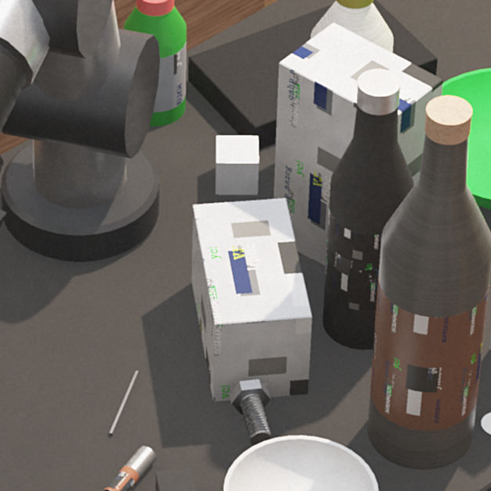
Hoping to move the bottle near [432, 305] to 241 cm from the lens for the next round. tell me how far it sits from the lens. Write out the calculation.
Actual size ~ 7.5 cm
Opposite edges: (379, 278), (488, 287)
Size in pixels = sqrt((488 - 379)**2 + (287 - 278)**2) = 109 px
Focal length ~ 3000 px
Depth = focal length * actual size / size in pixels = 3000 * 7.5 / 109 = 206.4 cm
